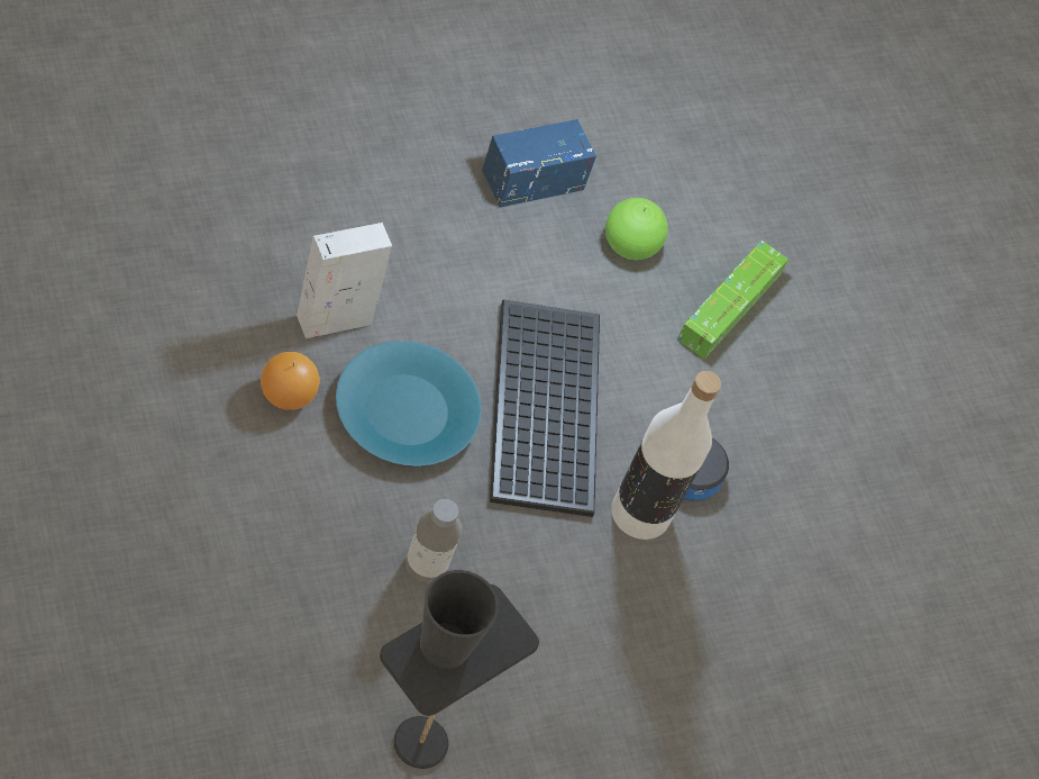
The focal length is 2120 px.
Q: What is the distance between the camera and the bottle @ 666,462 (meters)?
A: 2.5 m
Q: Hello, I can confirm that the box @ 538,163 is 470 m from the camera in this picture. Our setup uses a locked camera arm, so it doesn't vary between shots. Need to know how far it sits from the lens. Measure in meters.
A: It looks closer to 2.8 m, so I'd double-check that 470 m.
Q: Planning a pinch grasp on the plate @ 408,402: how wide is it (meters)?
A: 0.2 m
